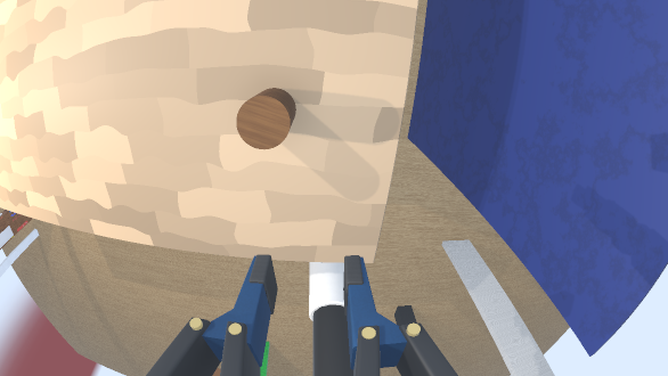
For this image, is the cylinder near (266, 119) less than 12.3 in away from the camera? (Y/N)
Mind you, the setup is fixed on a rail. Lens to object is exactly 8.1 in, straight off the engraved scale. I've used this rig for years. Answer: Y
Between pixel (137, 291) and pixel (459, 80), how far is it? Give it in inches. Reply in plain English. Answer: It comes to 82.9 in.
